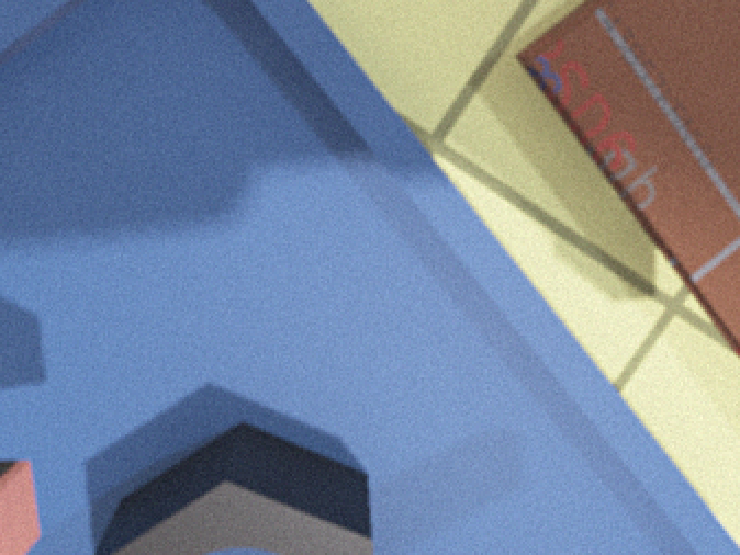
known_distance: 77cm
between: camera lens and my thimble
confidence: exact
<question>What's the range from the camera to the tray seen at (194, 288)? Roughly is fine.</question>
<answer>14cm</answer>
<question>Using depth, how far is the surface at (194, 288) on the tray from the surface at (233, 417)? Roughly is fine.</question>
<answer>2cm</answer>
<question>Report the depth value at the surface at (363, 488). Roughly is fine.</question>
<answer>14cm</answer>
